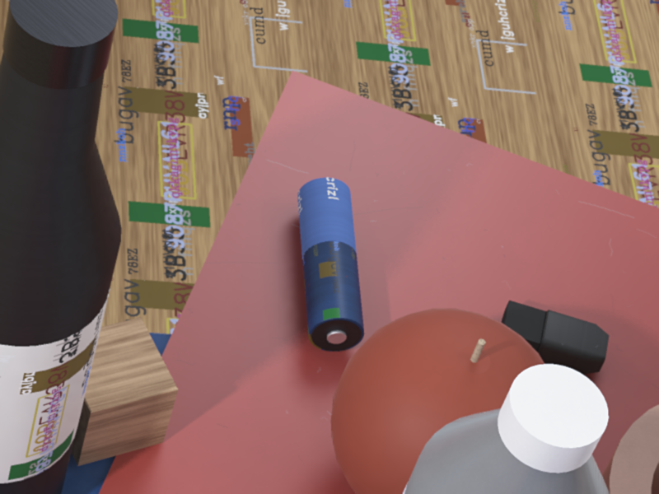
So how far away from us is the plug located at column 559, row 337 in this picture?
The plug located at column 559, row 337 has a depth from the camera of 0.894 m.
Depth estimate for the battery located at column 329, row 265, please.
Along the camera's viewing axis, the battery located at column 329, row 265 is 0.882 m out.
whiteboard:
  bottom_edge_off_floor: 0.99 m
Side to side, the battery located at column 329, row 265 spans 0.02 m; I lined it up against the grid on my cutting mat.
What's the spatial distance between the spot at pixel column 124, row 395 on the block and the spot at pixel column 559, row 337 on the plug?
From the spot at pixel column 124, row 395 on the block to the spot at pixel column 559, row 337 on the plug it is 0.179 m.
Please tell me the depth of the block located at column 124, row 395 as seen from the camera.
The camera is separated from the block located at column 124, row 395 by 0.791 m.
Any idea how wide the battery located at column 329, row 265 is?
The span of the battery located at column 329, row 265 from edge to edge is 0.02 m.
